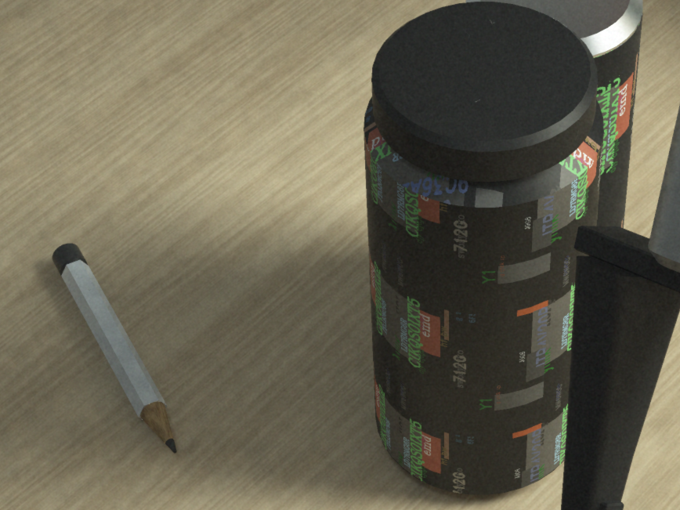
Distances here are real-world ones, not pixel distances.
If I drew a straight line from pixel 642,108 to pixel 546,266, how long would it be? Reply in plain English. A string stretched from pixel 642,108 to pixel 546,266 would measure 8.5 inches.
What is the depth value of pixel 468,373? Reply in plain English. The distance from the camera to pixel 468,373 is 23.2 inches.
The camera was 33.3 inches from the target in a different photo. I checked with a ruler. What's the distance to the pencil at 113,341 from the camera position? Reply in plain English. Seen from the camera, the pencil at 113,341 lies at a depth of 26.7 inches.
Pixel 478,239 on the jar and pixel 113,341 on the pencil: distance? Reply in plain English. The straight-line distance between pixel 478,239 on the jar and pixel 113,341 on the pencil is 6.9 inches.
